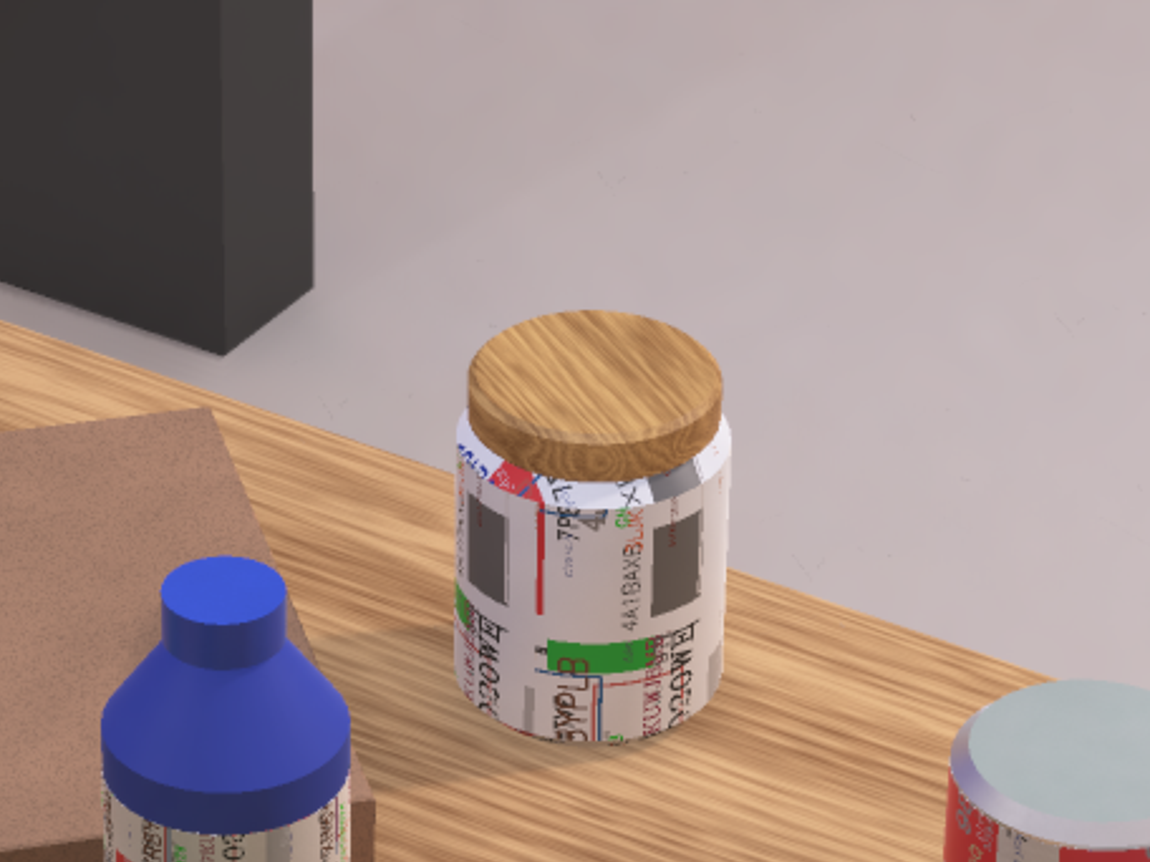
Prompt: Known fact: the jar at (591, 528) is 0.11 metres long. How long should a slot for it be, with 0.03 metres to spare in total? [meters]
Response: 0.14 metres

